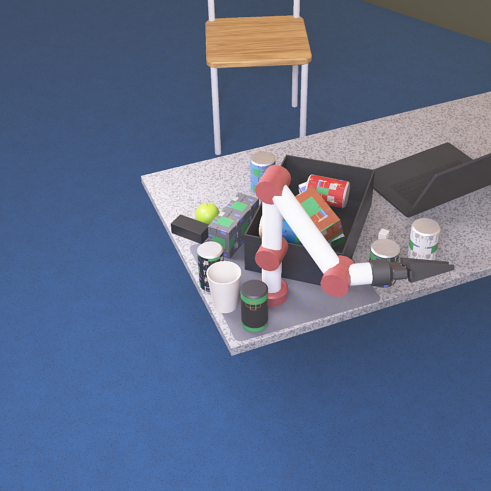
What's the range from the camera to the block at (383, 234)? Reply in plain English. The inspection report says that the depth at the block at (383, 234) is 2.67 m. The block at (383, 234) sits 2.67 m from the camera.
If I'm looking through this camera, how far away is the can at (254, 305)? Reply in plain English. The range from the camera to the can at (254, 305) is 2.31 m.
